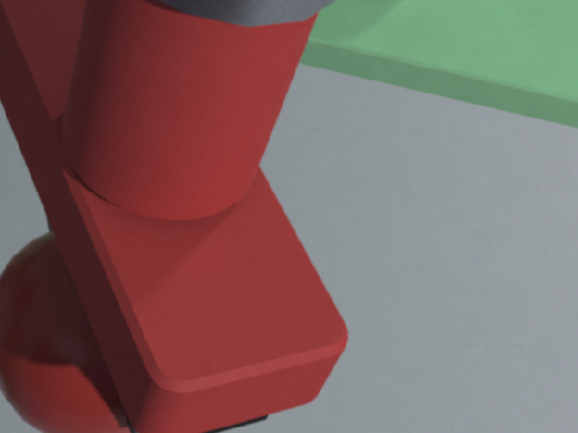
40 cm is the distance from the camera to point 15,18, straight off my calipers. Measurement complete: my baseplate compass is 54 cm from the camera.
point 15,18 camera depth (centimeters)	40
